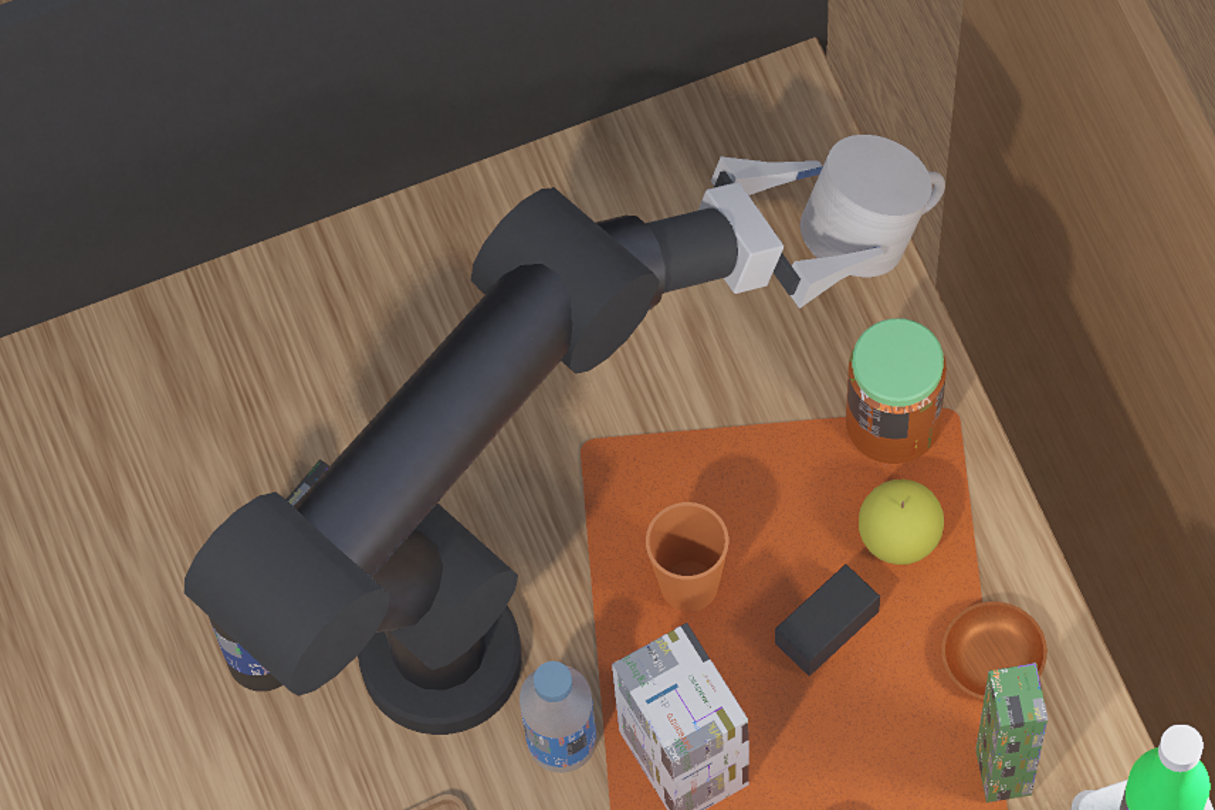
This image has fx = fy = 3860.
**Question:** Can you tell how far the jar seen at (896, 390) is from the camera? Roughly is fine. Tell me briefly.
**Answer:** The depth is 3.1m.

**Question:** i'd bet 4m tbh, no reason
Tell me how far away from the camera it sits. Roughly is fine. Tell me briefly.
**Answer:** It's 3.1m away.

